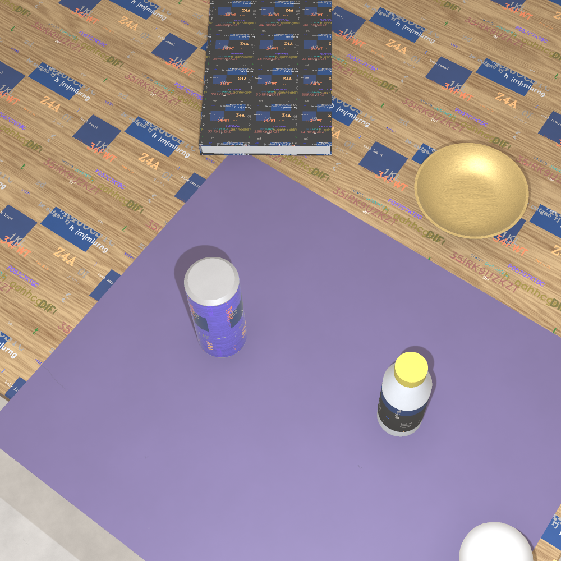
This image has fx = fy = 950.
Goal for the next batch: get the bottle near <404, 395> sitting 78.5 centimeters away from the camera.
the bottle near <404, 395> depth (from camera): 88.1 centimeters
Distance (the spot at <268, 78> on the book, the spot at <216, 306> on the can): 37.8 centimeters
